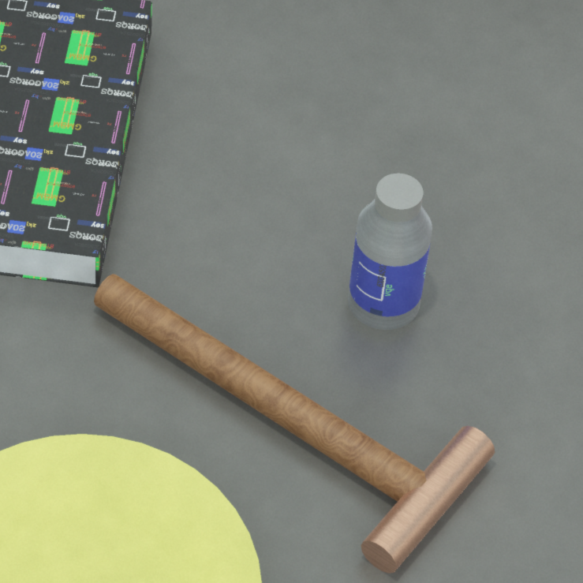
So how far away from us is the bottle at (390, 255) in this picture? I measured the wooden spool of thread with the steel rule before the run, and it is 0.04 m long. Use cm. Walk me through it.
Physical size ≈ 4.7 cm
Opposite edges: (354, 246), (427, 256)
Apparent size = √((427 - 354)² + (256 - 246)²) = 74 px
Focal length ≈ 2420 px
Distance = focal length × physical size / apparent size = 2420 × 4.7 / 74 = 153.7 cm
